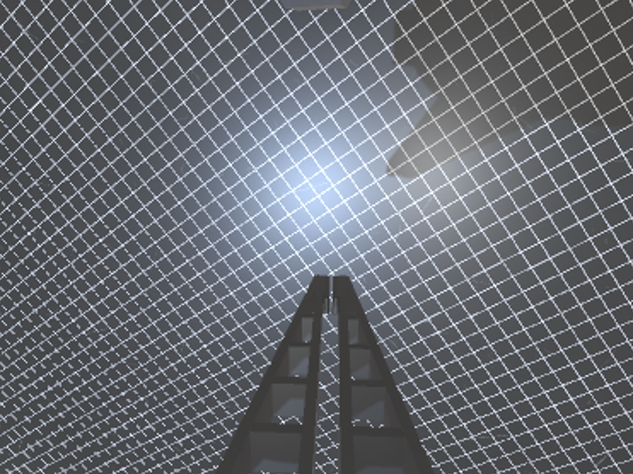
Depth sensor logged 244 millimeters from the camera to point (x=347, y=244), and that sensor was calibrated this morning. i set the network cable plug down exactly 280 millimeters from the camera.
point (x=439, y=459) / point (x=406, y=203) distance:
156 millimeters
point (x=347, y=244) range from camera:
244 millimeters
